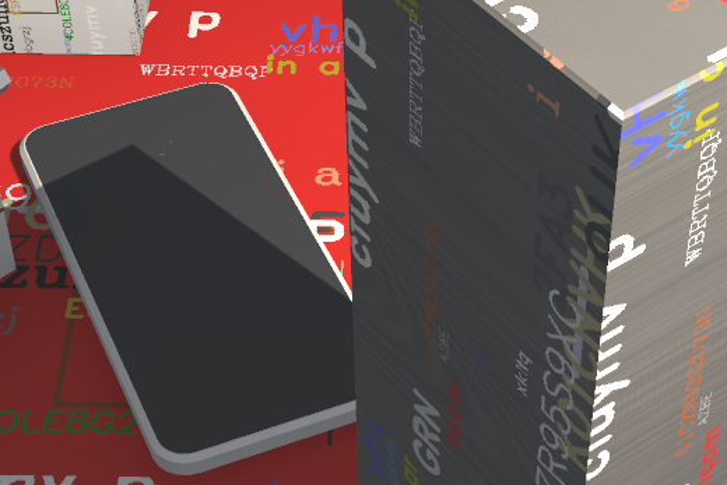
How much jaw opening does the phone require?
7.1 cm
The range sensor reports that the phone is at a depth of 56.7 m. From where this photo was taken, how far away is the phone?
Roughly 56.7 cm. The 56.7 m figure must have the wrong number or unit.
